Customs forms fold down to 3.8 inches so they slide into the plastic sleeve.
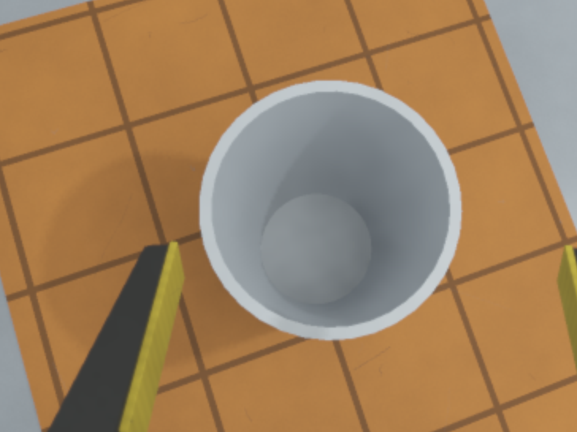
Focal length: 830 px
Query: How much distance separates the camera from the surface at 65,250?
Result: It's roughly 12.4 inches from the lens.
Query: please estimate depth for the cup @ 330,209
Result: It's 12.3 inches away.
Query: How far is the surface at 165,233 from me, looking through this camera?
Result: It's about 12.4 inches away.
